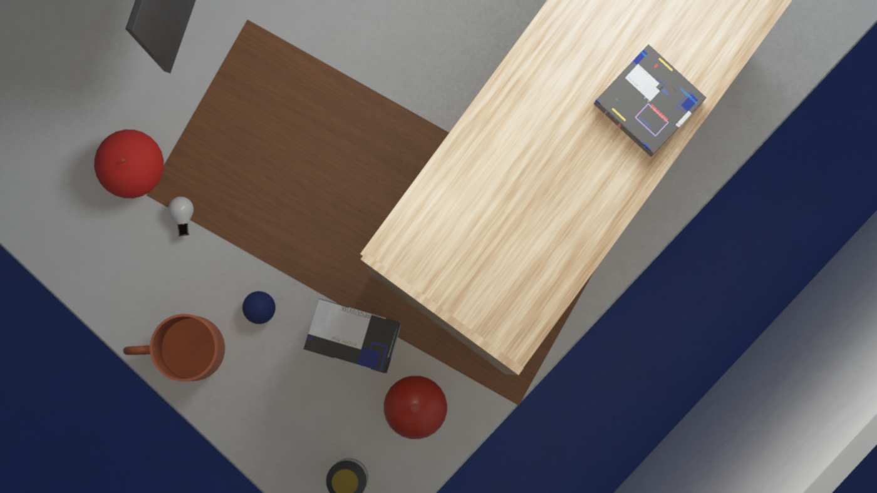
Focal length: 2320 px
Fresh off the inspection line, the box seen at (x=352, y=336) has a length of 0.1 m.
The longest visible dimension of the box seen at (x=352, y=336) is 0.1 m.
